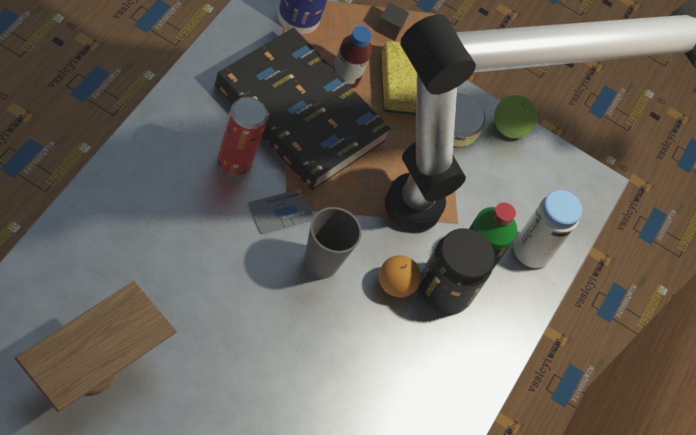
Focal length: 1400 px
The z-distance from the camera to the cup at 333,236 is 1.99m.
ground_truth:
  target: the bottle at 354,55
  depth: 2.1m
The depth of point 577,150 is 2.22m.
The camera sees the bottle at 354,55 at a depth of 2.1m.
